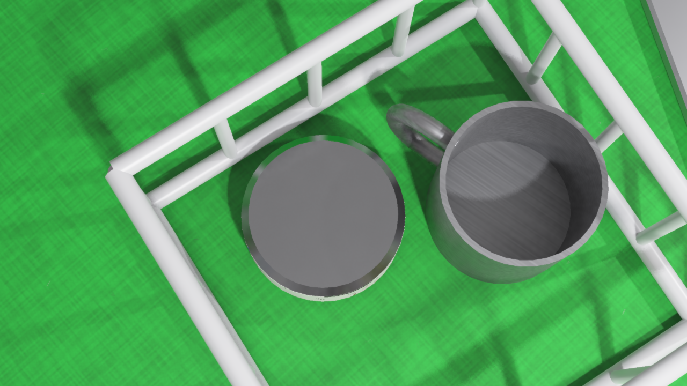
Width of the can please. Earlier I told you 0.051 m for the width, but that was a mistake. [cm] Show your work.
Depth ~ 58.0 cm
Opposite edges: (265, 275), (381, 159)
Apparent span = sqrt((381 - 265)**2 + (275 - 159)**2) = 164 px
Focal length ~ 1130 px
Actual span = depth * apparent span / focal length = 58.0 * 164 / 1130 = 8.4 cm
